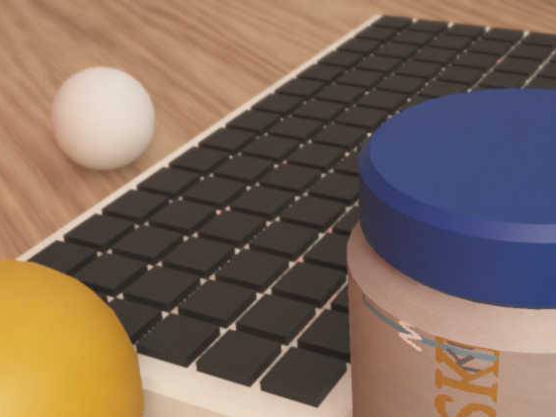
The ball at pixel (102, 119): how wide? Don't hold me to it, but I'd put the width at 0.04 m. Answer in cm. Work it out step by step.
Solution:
Depth ~ 37.6 cm
Endpoints: (50, 118), (154, 118)
Span in pixels = 154 - 50 = 104 px
Focal length ~ 990 px
Real span = depth * span in pixels / focal length = 37.6 * 104 / 990 = 3.9 cm
